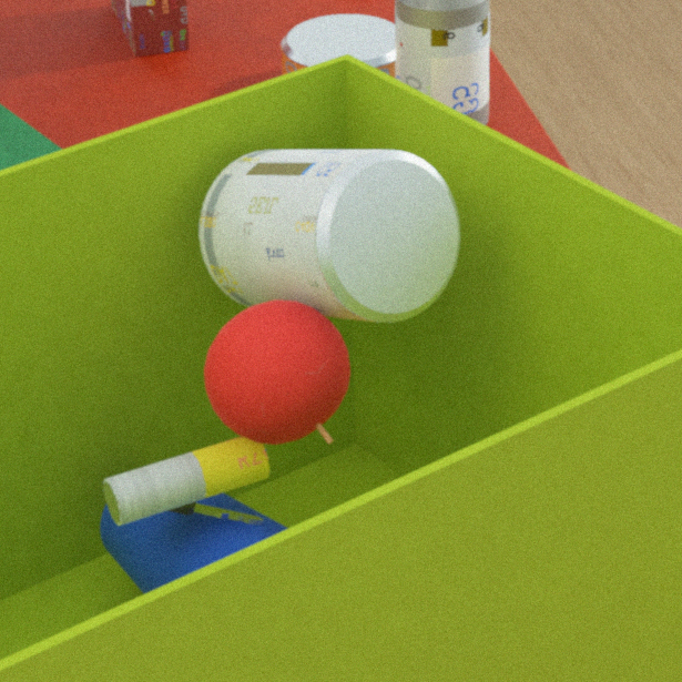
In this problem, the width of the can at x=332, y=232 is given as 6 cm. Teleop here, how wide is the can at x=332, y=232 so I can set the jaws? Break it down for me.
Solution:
Actual size ≈ 6.0 cm (your figure)
So the width is 6.0 cm.
